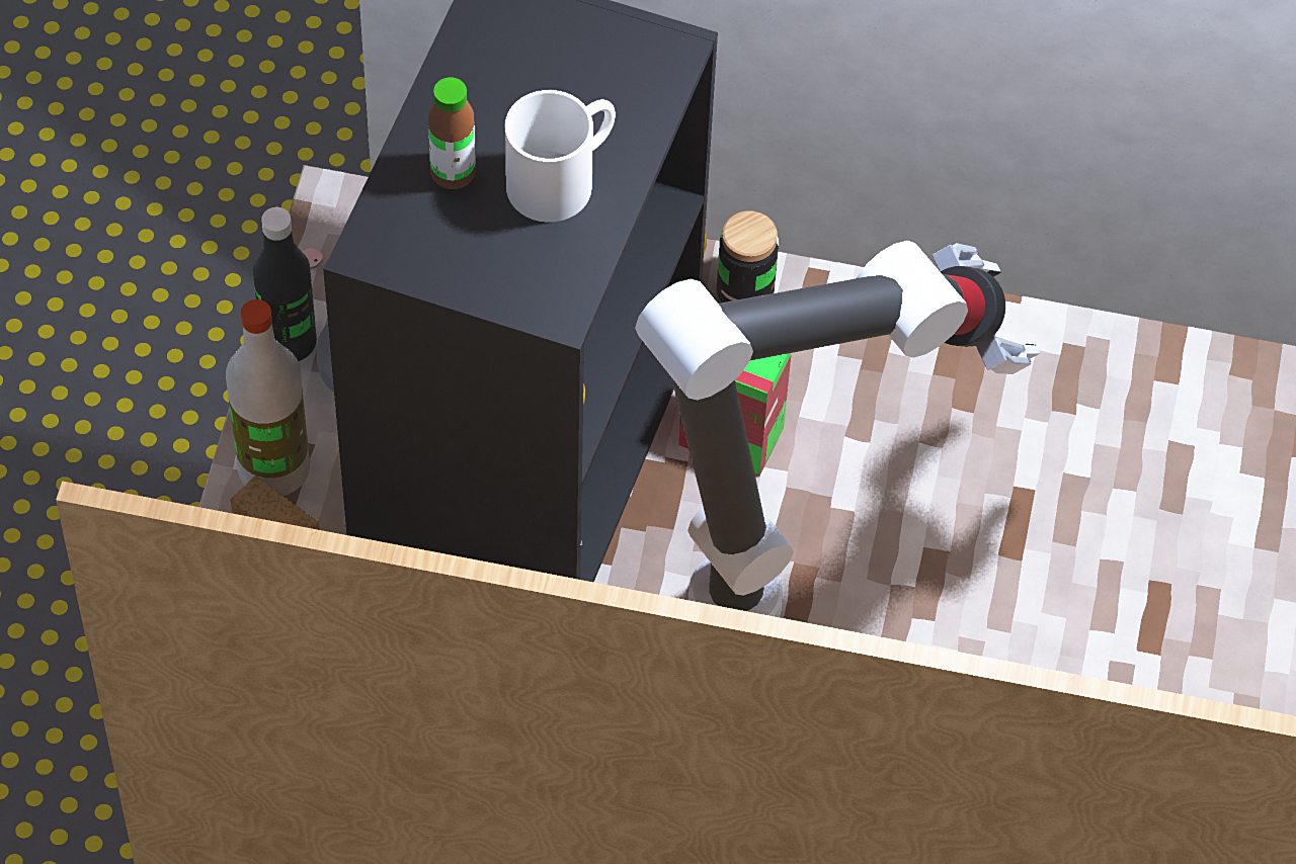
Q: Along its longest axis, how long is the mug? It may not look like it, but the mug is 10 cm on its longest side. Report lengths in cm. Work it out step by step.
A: Physical size = 10.0 cm (from the question)
There's nothing to calculate: the length is 10.0 cm.
